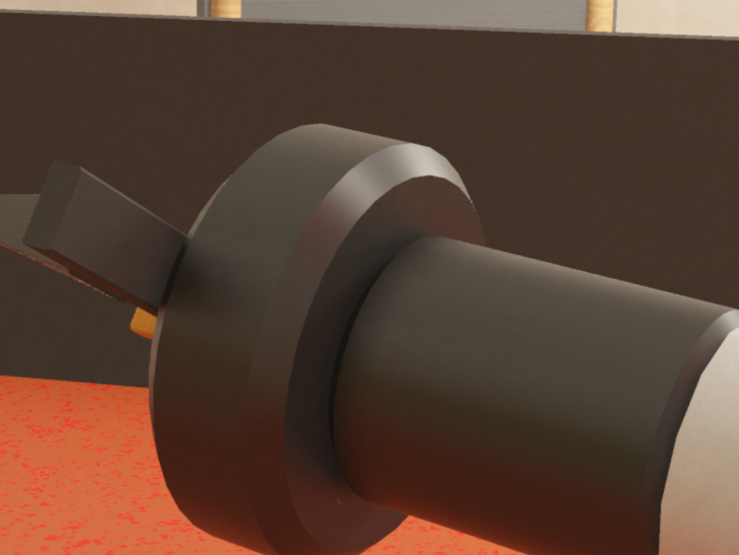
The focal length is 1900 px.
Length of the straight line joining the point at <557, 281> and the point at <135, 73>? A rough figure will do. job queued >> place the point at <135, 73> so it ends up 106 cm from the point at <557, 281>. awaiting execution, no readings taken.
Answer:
Roughly 78 cm in a straight line.
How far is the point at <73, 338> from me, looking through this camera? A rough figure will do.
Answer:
Its depth is about 111 cm.
